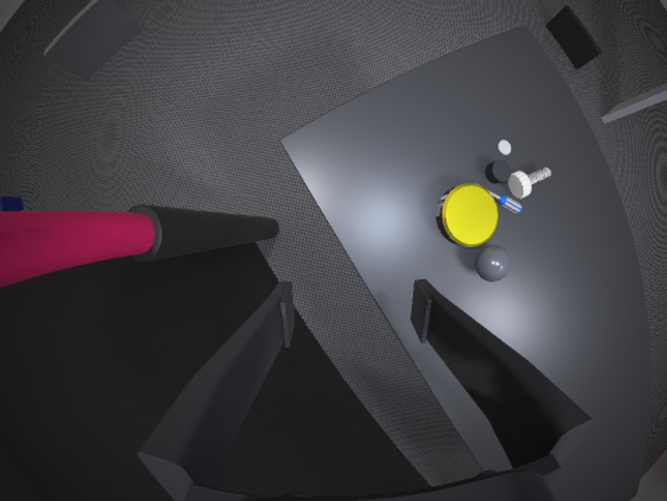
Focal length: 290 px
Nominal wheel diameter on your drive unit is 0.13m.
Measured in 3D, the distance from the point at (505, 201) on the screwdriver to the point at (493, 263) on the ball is 0.099m.
